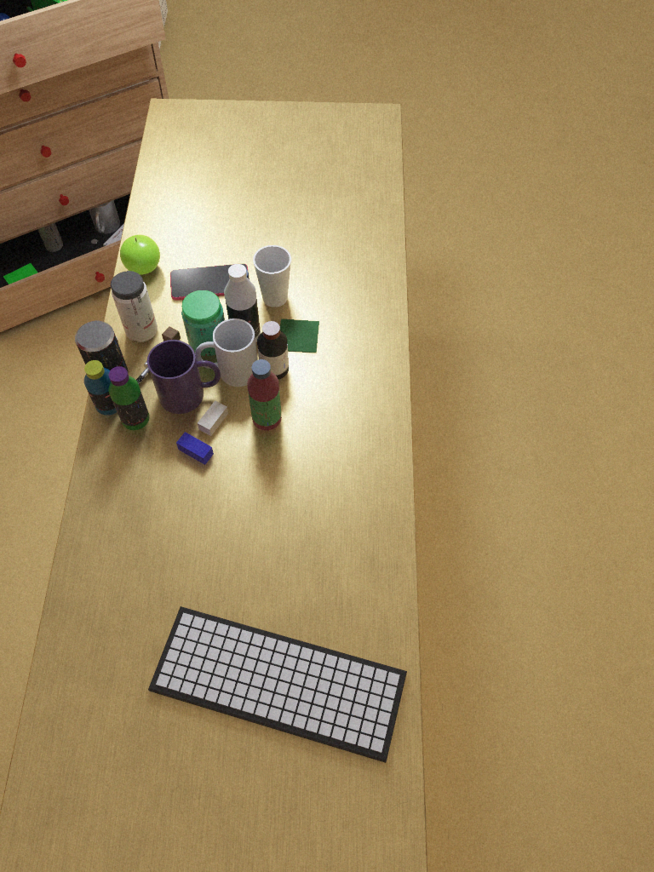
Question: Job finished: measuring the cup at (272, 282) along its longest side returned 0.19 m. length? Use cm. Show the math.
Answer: Actual size ≈ 19.0 cm (as stated)
There's nothing to calculate: the length is 19.0 cm.
